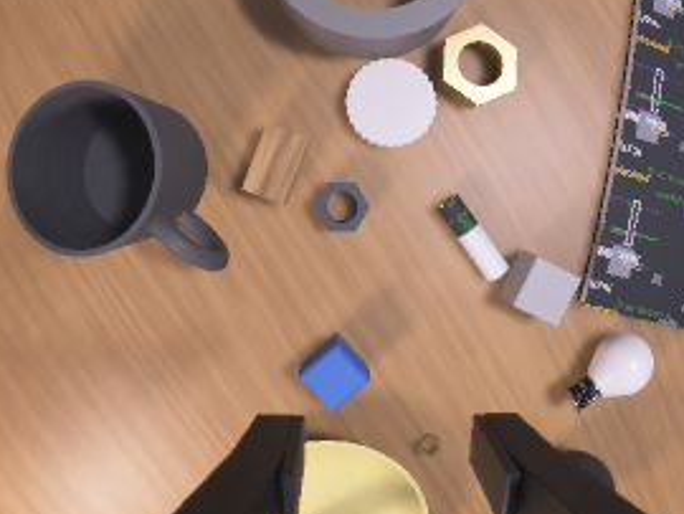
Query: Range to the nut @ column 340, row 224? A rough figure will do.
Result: The nut @ column 340, row 224 is at a depth of 30cm.
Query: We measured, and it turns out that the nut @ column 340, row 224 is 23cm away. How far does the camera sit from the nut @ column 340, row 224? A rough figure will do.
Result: The depth of the nut @ column 340, row 224 is 23cm.
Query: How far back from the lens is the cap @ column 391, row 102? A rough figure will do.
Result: The camera is separated from the cap @ column 391, row 102 by 22cm.
